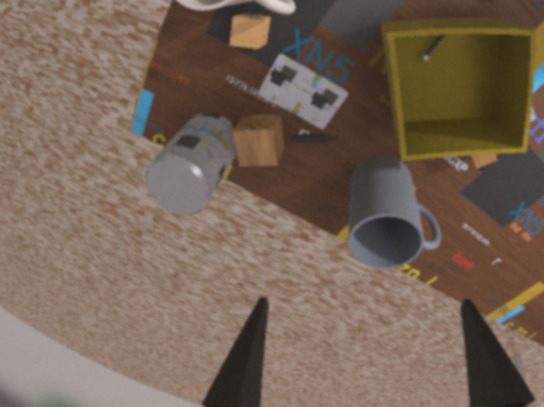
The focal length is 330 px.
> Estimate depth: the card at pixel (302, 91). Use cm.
The depth is 35 centimetres.
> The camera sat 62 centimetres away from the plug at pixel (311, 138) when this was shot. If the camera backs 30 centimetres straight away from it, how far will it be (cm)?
It works out to 92 centimetres.
